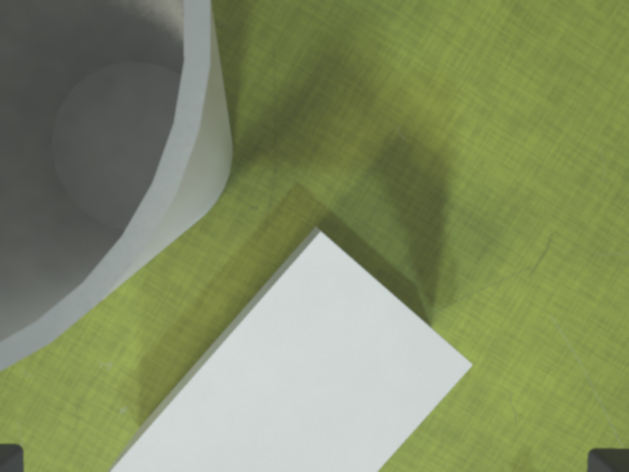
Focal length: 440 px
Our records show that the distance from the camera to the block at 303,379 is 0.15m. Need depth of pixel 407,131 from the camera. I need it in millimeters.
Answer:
194 mm
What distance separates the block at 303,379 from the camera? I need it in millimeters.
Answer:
150 mm
